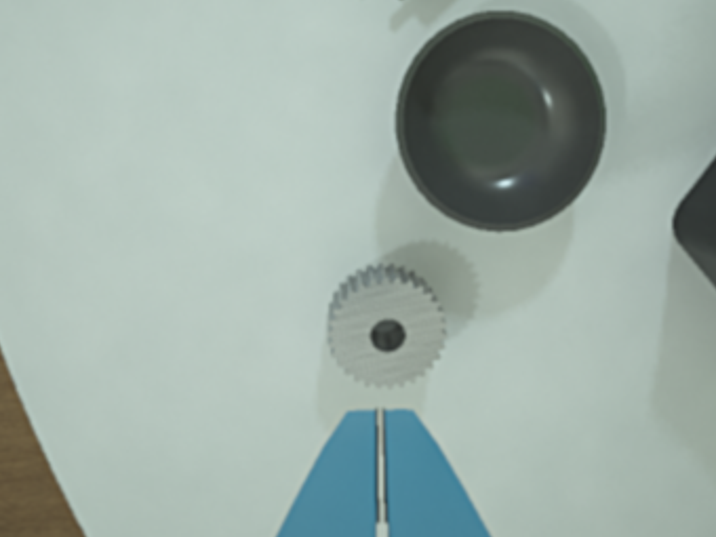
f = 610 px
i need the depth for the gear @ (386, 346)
0.253m
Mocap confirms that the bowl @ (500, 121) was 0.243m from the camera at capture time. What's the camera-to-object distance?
0.243m
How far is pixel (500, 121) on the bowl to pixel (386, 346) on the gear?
0.105m
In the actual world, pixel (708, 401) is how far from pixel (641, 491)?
0.062m
